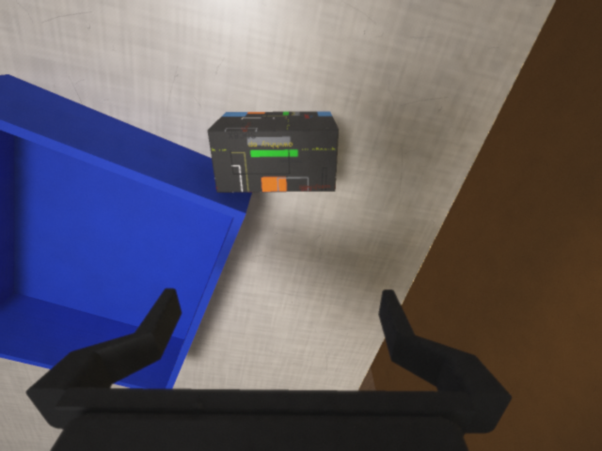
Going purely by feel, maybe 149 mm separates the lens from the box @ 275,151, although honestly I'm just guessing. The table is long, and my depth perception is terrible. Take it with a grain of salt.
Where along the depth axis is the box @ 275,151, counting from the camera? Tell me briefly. 194 mm from the camera.
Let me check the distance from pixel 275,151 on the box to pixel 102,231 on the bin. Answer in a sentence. That's roughly 195 mm.
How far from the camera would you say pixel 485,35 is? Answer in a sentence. I'd say 214 mm.
